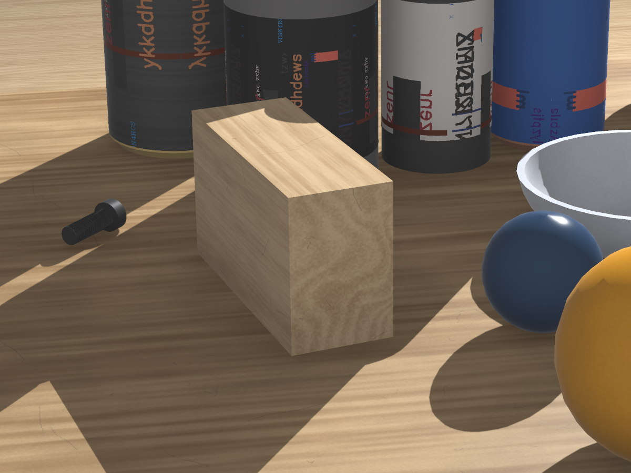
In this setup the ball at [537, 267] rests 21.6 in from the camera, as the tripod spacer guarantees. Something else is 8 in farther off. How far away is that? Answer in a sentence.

That comes to 29.6 in.

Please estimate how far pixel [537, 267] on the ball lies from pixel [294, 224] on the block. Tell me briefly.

2.8 in

